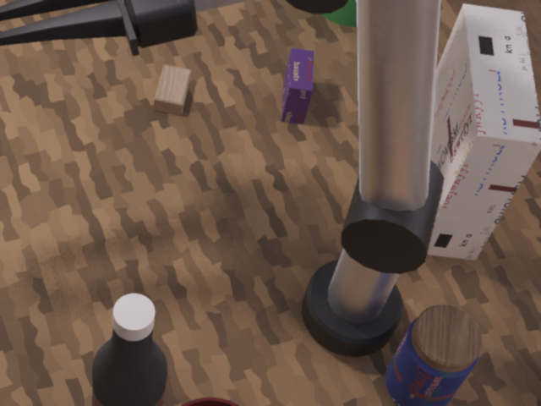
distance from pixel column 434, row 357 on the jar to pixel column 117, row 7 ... 40.7cm
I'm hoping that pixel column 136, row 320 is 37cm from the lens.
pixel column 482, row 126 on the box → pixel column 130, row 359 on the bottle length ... 39cm
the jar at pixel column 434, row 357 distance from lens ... 87.7cm
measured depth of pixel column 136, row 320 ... 71.7cm
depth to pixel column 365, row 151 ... 78.3cm
